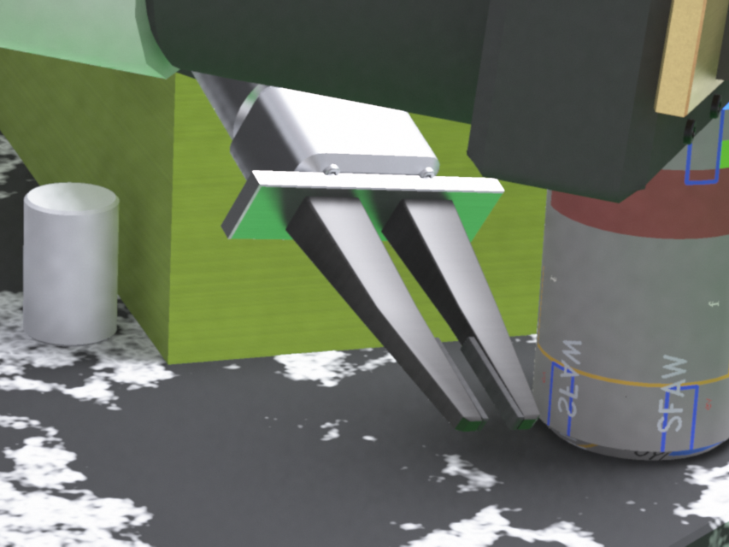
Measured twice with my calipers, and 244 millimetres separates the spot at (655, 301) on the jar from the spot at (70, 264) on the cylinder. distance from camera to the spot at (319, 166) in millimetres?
848
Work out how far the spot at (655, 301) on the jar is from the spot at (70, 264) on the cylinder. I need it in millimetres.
244
